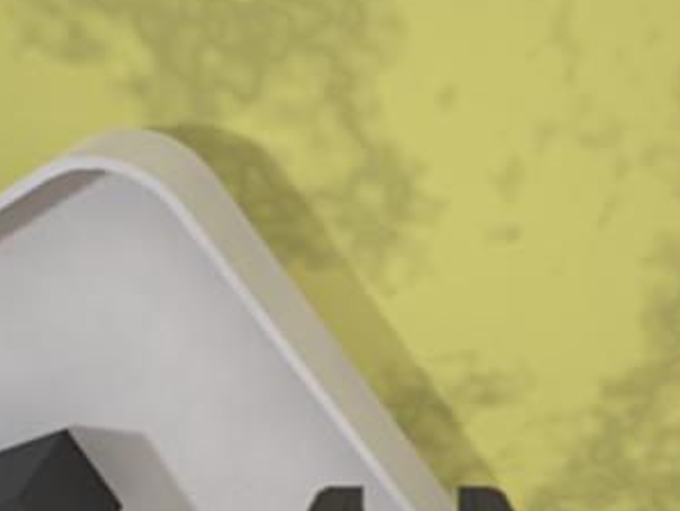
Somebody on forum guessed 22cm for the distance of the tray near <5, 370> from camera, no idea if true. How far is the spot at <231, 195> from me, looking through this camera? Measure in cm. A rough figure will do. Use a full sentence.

Along the camera's viewing axis, the spot at <231, 195> is 17cm out.

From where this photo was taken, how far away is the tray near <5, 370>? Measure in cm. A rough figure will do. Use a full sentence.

The camera sees the tray near <5, 370> at a depth of 19cm.

